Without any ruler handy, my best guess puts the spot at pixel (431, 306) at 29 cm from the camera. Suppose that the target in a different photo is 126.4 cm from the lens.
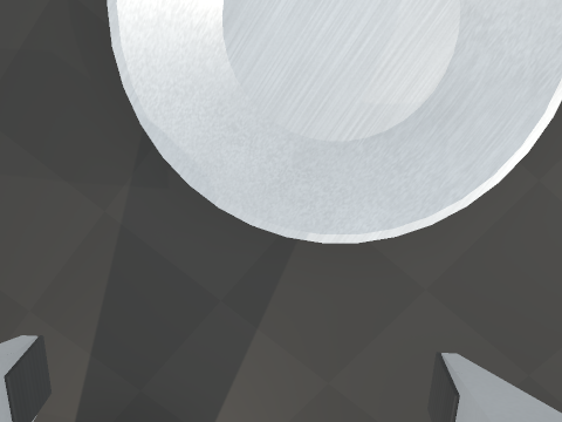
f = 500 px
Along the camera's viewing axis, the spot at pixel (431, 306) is 20.1 cm out.
